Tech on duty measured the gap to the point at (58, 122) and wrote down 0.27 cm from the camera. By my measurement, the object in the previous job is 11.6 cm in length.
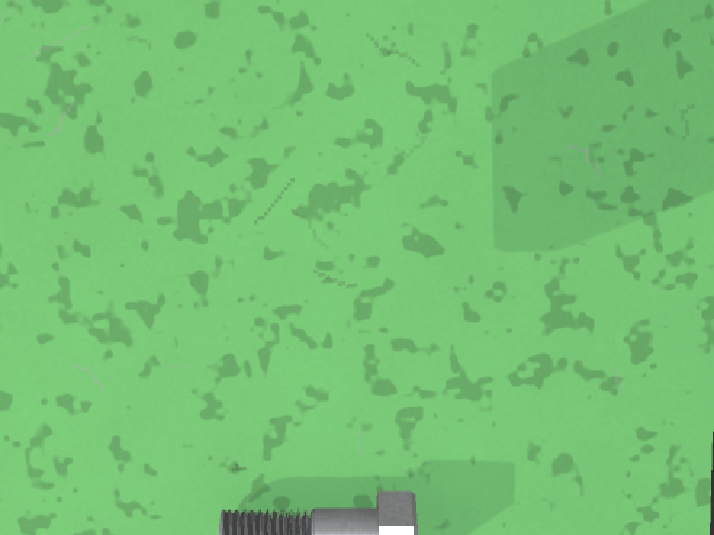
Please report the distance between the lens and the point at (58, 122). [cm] About 17.9 cm, going by the photo. Is 0.27 cm a typo?
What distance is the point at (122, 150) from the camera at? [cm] Around 17.9 cm.
